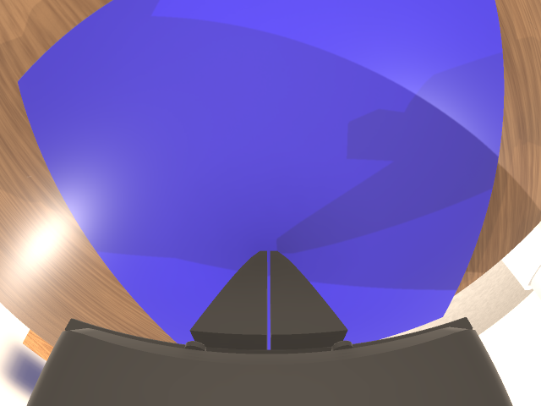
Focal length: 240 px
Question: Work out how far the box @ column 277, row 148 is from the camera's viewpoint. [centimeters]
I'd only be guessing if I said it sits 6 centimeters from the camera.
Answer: 8 centimeters

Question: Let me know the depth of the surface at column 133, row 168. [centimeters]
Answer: 8 centimeters

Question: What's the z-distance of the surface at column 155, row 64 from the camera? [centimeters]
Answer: 6 centimeters

